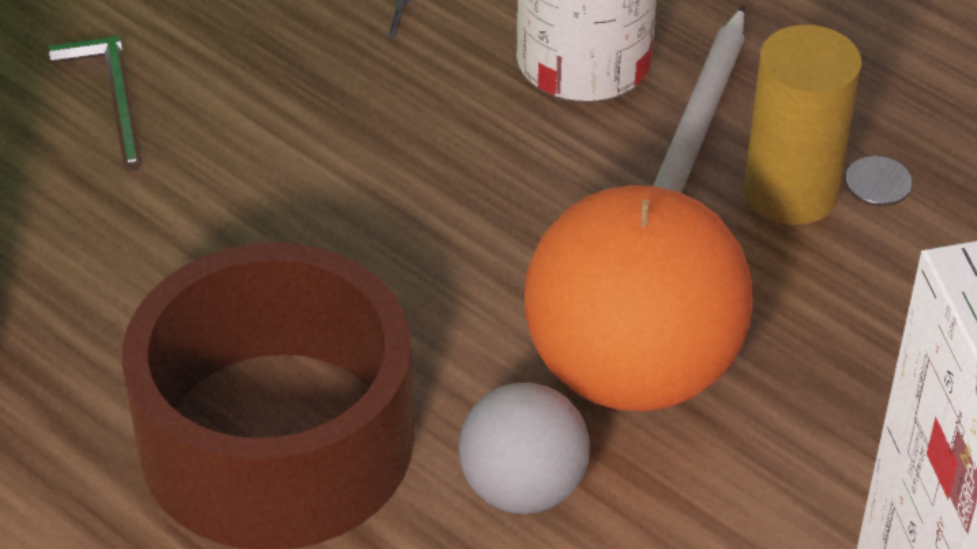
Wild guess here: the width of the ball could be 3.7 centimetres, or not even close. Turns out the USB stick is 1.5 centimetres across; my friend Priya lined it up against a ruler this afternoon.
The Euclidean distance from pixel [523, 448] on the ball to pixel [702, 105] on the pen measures 20.4 centimetres.
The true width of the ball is 4.2 centimetres.
